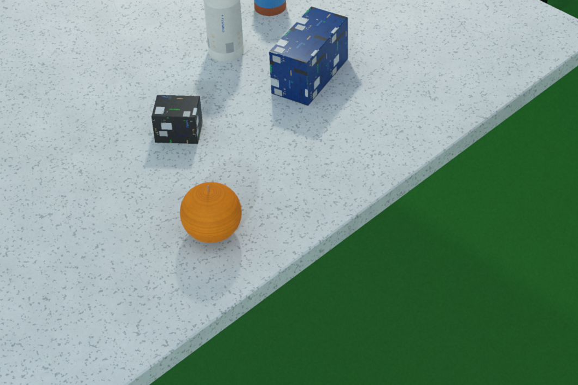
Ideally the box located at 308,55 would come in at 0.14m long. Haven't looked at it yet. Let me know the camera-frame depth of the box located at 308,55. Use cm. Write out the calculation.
Real size ≈ 15.1 cm
Opposite edges: (275, 94), (342, 15)
Apparent size = √((342 − 275)² + (94 − 15)²) = 104 px
Focal length ≈ 1220 px
Distance = focal length × real size / apparent size = 1220 × 15.1 / 104 = 177.1 cm
